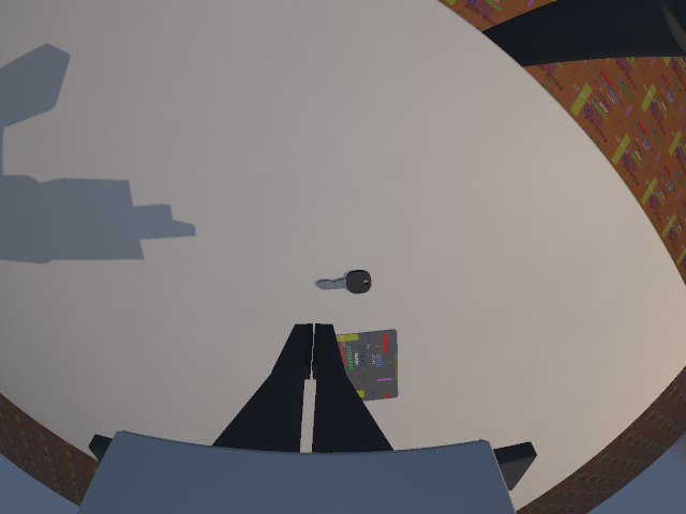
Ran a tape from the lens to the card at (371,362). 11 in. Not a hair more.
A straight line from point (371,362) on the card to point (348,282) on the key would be 3 in long.
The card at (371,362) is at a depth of 11 in.
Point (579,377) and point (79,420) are 25 in apart.
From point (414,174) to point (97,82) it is 9 in.
